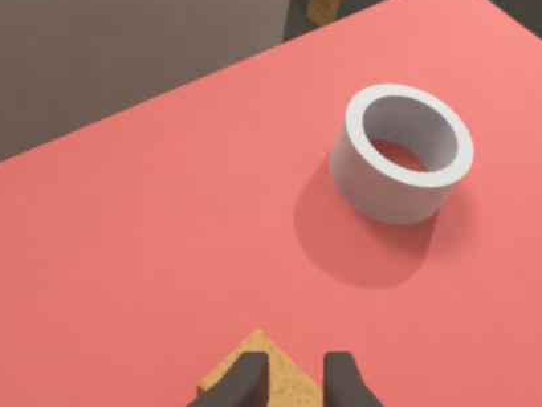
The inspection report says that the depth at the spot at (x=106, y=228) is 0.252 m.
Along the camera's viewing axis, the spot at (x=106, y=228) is 0.252 m out.
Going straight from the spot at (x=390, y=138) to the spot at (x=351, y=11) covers 1.508 m.
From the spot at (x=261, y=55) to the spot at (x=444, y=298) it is 0.223 m.
